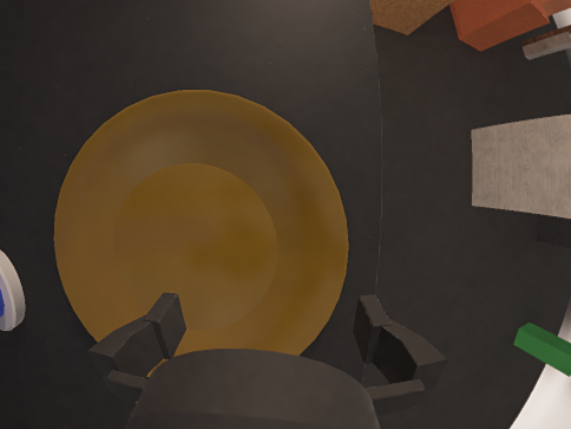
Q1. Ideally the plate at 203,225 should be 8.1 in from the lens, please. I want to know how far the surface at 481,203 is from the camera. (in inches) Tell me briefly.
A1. The surface at 481,203 sits 46.5 in from the camera.

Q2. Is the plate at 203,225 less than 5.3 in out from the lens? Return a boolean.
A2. false

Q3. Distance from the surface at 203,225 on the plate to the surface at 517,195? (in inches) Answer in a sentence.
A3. The direct distance between the surface at 203,225 on the plate and the surface at 517,195 works out to 57.2 in.

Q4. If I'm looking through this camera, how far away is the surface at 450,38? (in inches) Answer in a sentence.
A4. The distance from the camera to the surface at 450,38 is 45.5 in.

